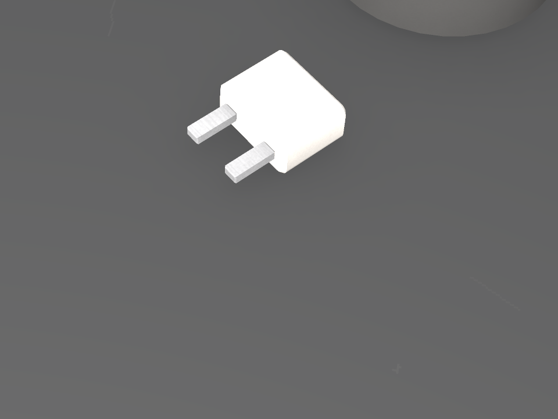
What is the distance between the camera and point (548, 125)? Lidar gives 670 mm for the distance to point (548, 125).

670 mm

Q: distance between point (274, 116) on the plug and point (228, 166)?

34 mm

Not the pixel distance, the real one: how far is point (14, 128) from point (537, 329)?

273 mm

